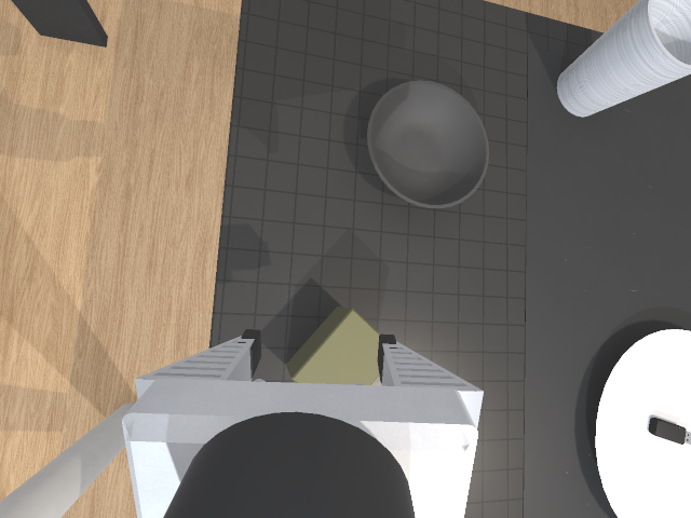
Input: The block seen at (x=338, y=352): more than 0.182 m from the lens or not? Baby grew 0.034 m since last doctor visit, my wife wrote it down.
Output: Yes
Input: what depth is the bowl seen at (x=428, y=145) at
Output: 0.346 m
